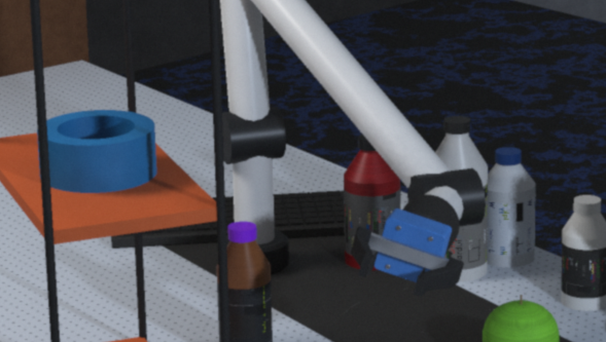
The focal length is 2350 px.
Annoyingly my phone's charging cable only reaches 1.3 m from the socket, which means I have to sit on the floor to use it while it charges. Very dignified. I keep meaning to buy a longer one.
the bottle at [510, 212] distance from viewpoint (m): 2.73
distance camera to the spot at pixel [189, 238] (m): 2.85
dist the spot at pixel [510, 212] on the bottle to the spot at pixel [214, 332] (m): 0.39
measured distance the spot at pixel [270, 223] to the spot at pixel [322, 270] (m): 0.08
